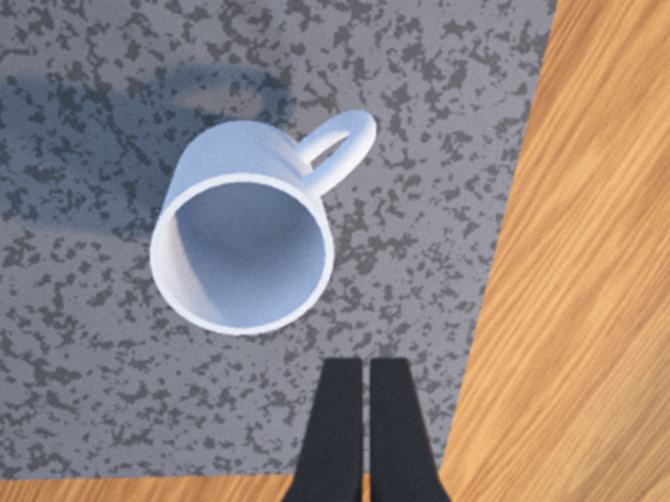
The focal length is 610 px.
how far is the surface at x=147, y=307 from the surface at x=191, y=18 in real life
14.8 cm
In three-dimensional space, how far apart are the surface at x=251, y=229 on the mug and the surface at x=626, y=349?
24.9 cm
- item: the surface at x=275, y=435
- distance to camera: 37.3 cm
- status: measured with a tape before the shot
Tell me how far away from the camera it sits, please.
37.3 cm
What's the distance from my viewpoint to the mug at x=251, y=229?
30.7 cm
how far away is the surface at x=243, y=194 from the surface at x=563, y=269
18.8 cm
